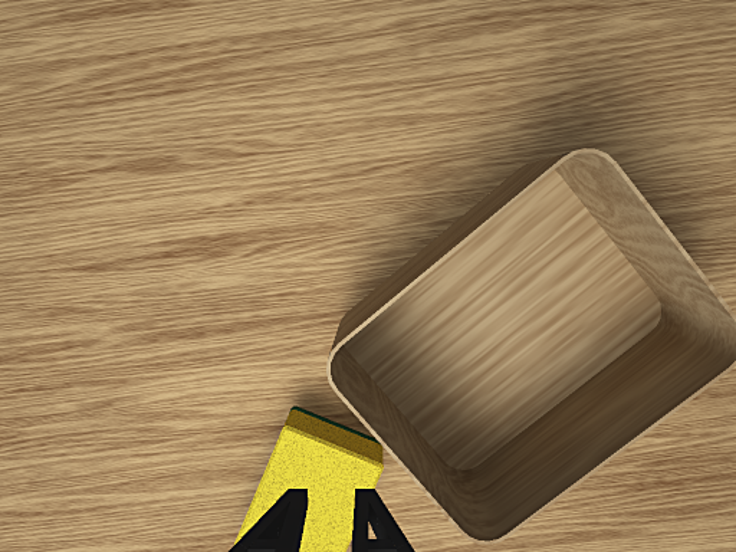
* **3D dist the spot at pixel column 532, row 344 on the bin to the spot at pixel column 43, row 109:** 0.379 metres
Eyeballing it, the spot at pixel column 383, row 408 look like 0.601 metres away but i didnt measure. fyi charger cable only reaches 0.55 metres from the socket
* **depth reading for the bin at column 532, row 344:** 0.379 metres
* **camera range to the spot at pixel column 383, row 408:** 0.351 metres
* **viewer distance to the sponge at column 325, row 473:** 0.358 metres
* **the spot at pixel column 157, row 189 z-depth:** 0.372 metres
